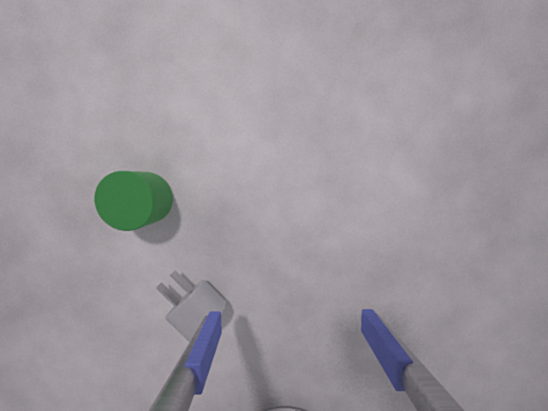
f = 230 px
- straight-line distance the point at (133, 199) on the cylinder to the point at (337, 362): 0.18 m
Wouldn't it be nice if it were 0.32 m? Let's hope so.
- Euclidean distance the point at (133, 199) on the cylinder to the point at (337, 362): 0.18 m
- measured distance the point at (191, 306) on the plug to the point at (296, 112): 0.14 m
